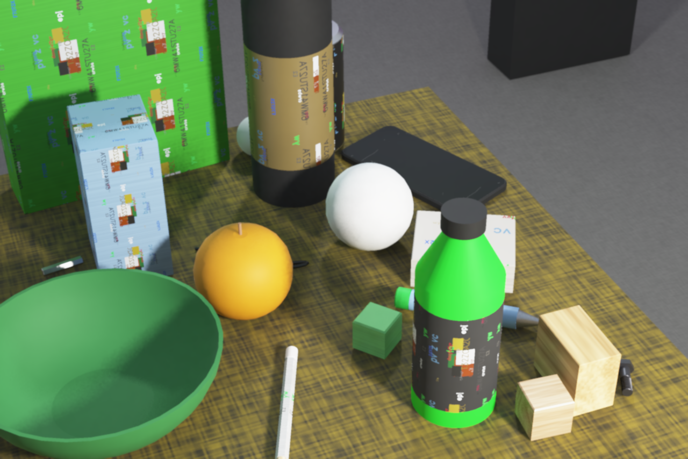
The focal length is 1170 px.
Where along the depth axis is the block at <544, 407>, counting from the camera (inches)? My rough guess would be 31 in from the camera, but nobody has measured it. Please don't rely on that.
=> 31.6 in
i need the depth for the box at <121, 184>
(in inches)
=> 35.9 in
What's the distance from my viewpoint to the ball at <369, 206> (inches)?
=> 37.5 in
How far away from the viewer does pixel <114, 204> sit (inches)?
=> 36.2 in
